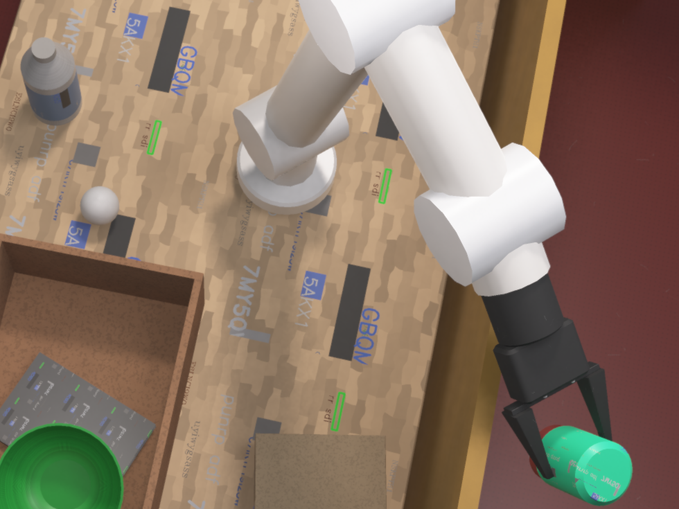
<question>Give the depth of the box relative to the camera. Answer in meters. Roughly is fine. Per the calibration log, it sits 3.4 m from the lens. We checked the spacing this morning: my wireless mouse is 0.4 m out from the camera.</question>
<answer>No need to estimate: it's 3.4 m.</answer>
